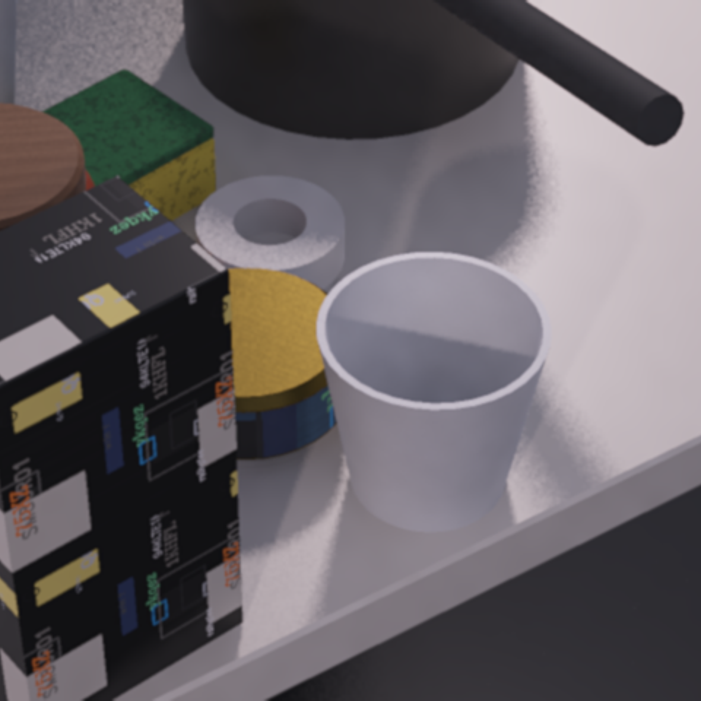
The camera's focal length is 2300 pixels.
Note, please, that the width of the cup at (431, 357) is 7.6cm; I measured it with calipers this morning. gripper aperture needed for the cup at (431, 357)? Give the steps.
True size = 7.6 cm (as stated)
No estimate is needed, so the answer is 7.6 cm.
